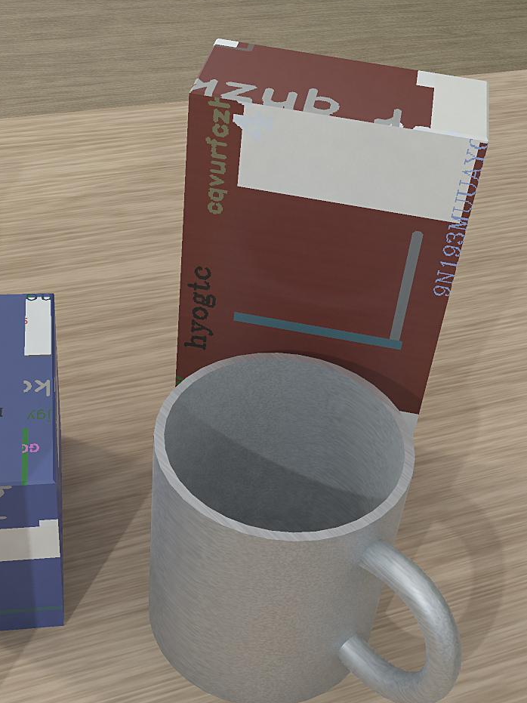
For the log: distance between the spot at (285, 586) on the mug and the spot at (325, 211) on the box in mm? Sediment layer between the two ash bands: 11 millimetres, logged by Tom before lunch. 113
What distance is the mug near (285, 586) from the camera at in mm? 292
